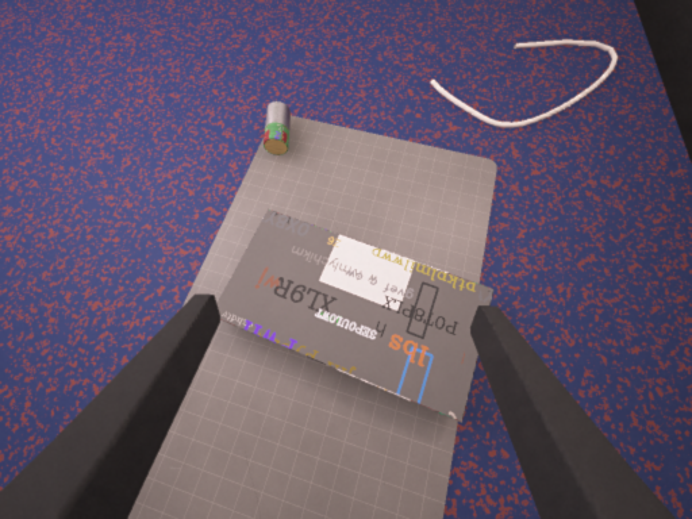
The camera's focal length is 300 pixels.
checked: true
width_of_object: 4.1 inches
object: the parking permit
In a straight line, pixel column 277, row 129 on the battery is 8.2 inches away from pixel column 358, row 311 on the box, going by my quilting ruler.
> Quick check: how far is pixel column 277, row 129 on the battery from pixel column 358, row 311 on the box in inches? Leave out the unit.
8.2
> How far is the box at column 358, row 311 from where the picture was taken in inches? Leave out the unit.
9.6
